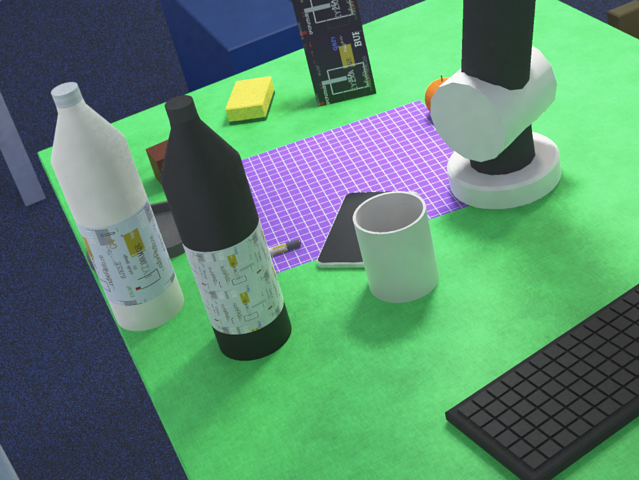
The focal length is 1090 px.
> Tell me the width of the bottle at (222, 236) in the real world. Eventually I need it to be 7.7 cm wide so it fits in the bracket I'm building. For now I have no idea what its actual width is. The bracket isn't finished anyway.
8.6 cm.
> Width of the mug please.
8.2 cm.
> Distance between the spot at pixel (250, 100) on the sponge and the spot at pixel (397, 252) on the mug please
57.2 cm.
